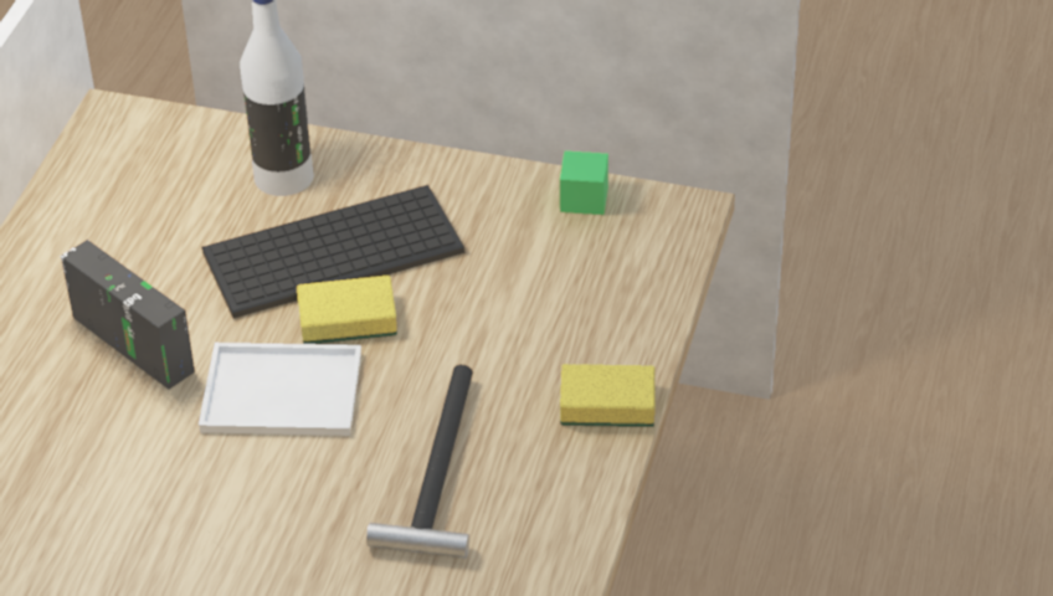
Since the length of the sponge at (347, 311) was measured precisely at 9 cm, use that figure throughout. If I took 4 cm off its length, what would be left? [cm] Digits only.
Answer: 5
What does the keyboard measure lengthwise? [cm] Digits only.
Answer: 24
